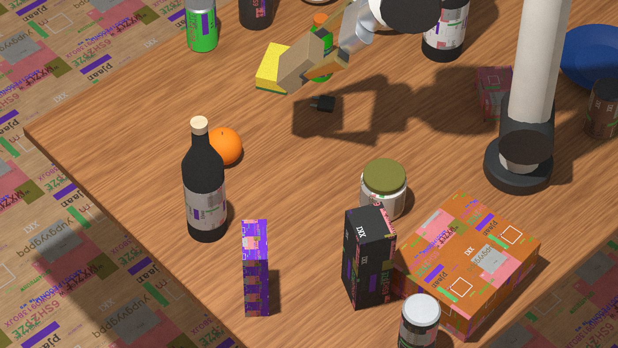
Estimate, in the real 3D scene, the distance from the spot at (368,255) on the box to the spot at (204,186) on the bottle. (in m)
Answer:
0.32 m
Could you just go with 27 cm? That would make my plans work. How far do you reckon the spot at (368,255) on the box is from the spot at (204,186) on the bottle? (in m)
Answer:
0.32 m
